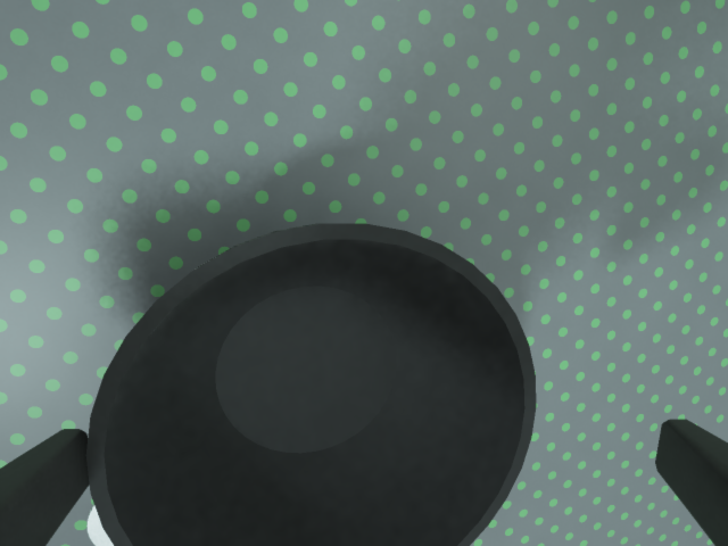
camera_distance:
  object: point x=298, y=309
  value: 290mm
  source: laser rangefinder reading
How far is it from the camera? 290mm
